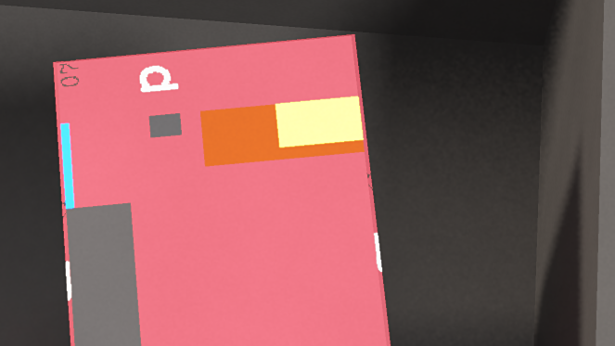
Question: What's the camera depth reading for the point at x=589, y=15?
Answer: 738 mm

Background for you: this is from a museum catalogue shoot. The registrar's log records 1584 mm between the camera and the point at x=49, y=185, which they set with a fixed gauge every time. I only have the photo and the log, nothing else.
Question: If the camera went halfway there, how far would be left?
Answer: 792 mm

